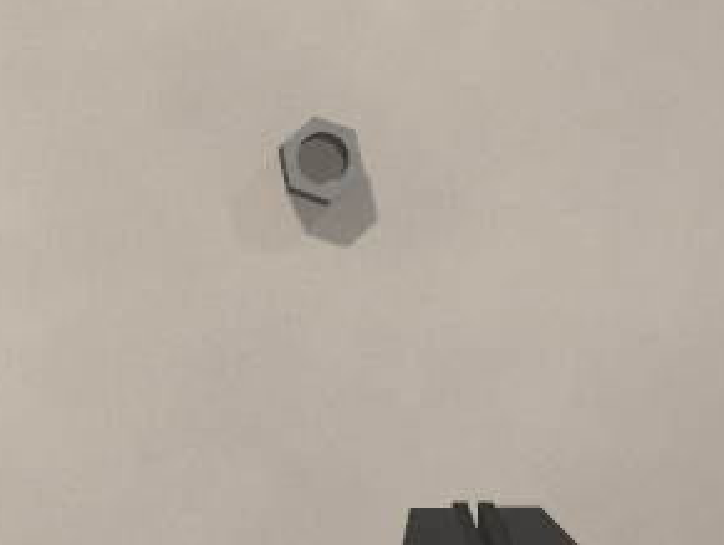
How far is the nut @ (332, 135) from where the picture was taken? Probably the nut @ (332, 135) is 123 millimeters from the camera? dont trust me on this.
143 millimeters
